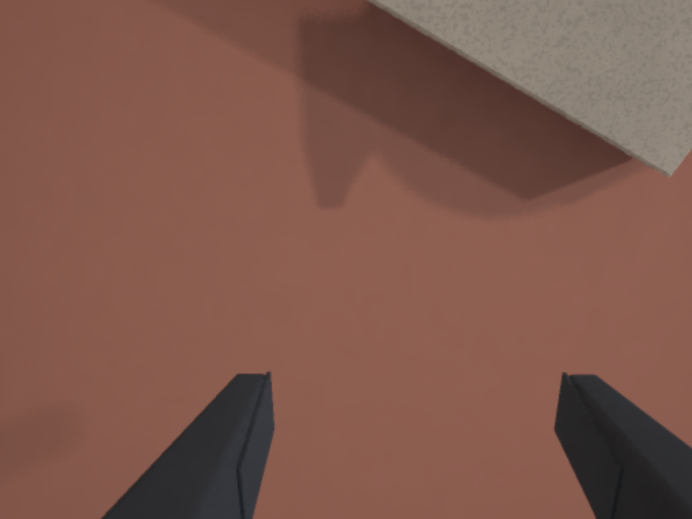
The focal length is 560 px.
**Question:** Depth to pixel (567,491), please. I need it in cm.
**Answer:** It's roughly 23.3 cm from the lens.

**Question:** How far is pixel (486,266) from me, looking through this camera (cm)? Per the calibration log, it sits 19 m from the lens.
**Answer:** That 19 m doesn't fit this picture. I'd estimate 19 cm.

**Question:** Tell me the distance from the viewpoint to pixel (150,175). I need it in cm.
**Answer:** 17.8 cm, roughly.

